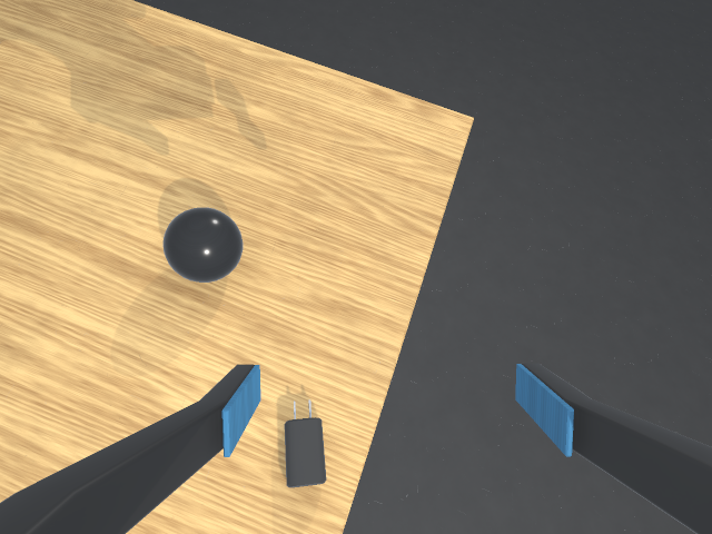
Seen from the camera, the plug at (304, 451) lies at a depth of 32.8 cm.
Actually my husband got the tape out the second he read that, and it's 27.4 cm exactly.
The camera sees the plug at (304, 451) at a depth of 27.4 cm.
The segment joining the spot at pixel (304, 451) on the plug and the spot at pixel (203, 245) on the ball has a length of 15.7 cm.
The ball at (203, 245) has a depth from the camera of 30.1 cm.
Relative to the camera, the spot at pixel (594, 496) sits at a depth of 81.3 cm.
